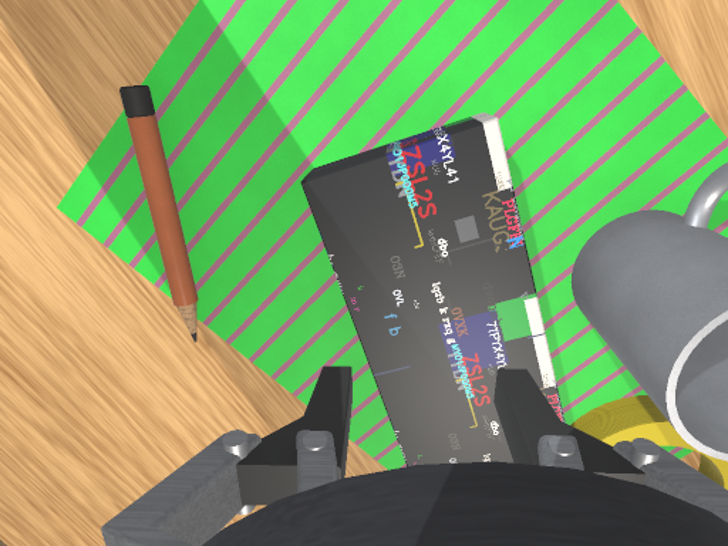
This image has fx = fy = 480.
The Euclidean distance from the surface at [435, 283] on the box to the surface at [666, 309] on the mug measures 0.093 m.
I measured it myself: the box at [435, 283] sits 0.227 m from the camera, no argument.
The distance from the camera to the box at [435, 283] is 0.227 m.
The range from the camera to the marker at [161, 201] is 0.246 m.
